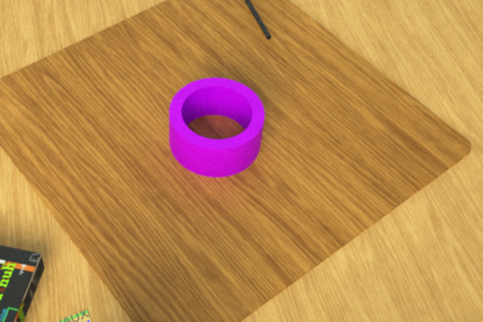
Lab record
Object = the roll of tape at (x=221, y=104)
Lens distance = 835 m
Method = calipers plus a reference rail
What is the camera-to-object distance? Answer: That 835 m doesn't fit this picture. I'd estimate 835 mm.
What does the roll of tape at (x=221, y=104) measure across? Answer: 99 mm
